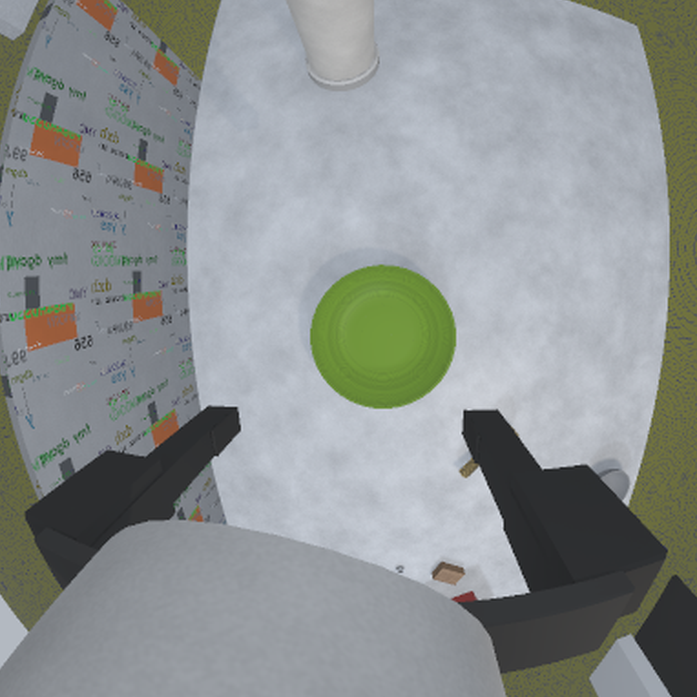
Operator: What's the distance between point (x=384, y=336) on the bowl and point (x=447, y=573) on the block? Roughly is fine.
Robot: Approximately 38 cm
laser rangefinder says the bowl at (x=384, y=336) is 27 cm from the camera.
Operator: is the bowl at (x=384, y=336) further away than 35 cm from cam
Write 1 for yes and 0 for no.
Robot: 0
